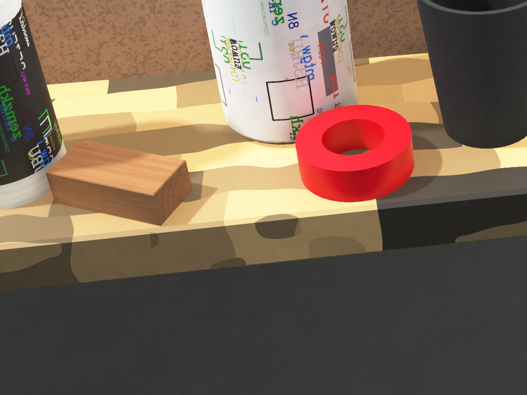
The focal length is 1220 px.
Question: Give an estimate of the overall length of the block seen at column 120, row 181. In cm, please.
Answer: 7.1

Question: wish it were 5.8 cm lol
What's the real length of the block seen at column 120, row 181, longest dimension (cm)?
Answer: 7.1

